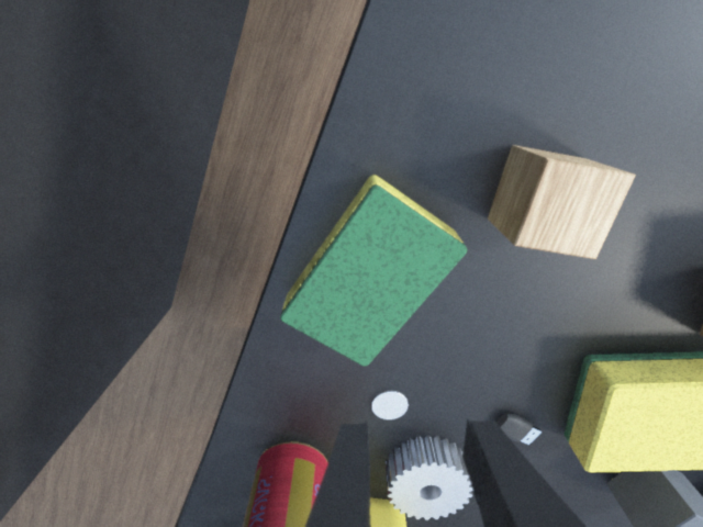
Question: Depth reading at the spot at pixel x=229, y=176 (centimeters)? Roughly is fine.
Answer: 93

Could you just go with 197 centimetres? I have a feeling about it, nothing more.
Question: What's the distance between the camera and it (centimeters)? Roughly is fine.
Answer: 93

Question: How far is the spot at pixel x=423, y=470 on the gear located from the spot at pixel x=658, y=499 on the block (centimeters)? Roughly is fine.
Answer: 17

